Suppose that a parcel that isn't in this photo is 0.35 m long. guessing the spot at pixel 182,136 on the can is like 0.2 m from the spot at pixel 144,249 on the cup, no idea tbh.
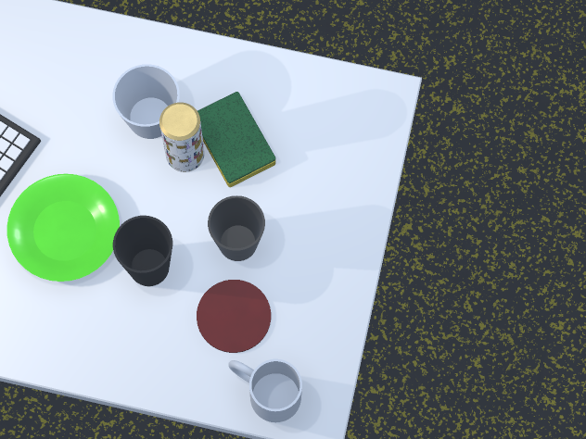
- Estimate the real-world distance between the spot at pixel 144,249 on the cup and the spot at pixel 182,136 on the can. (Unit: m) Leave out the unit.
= 0.18
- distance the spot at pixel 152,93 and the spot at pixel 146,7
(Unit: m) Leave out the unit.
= 1.09
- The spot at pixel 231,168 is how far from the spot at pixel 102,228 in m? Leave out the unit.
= 0.19
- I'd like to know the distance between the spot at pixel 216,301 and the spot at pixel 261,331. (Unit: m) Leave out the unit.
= 0.07
